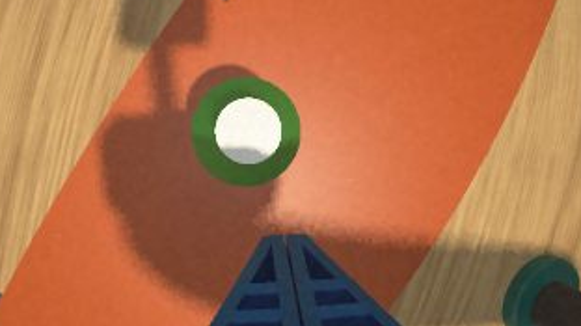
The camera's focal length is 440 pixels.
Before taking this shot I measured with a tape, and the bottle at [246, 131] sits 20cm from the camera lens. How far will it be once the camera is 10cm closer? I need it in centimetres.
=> 10cm.
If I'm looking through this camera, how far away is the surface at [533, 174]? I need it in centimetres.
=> 38.2cm.
